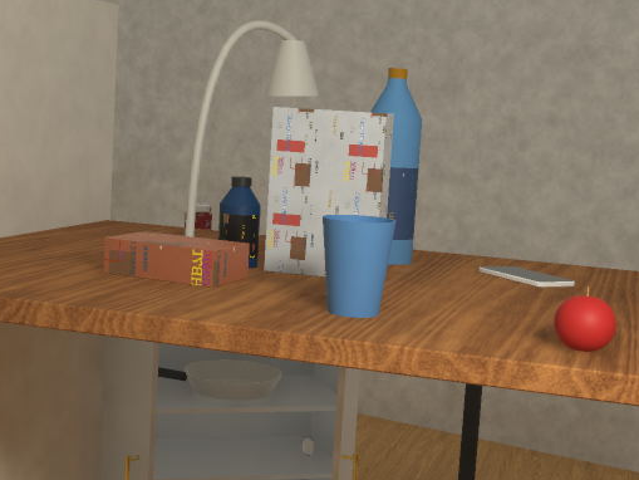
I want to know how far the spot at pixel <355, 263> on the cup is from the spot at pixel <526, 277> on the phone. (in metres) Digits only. 0.47
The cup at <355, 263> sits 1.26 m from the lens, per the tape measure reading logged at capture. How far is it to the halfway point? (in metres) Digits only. 0.63
